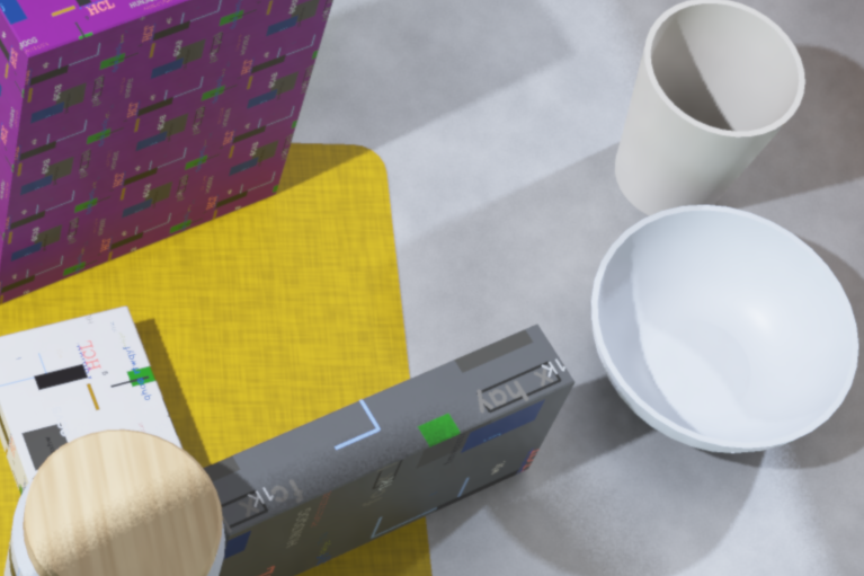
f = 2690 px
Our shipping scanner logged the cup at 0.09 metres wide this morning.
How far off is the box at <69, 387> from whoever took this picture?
1.51 metres.
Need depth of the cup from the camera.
1.68 metres.
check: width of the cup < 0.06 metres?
No.
